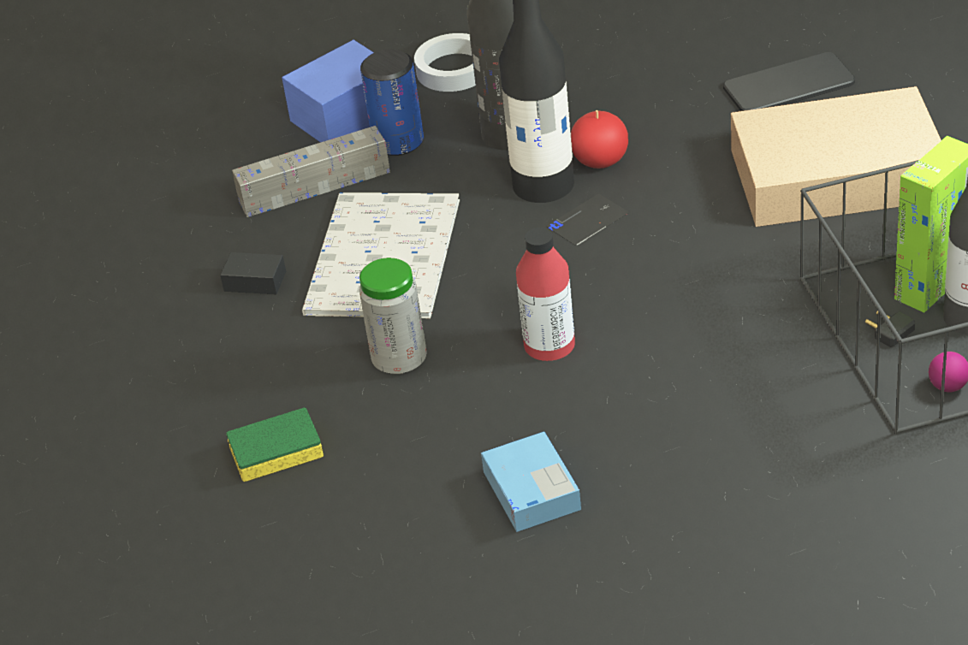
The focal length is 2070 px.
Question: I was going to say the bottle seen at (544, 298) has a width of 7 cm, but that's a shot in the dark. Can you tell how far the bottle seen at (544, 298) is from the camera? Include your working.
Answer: True span ≈ 5.6 cm
Edges: (519, 296), (570, 291)
Span in the image = √((570 − 519)² + (296 − 291)²) = 51 px
Distance from the camera = focal length × true span ÷ span in the image = 2070 × 5.6 ÷ 51 = 227.3 cm
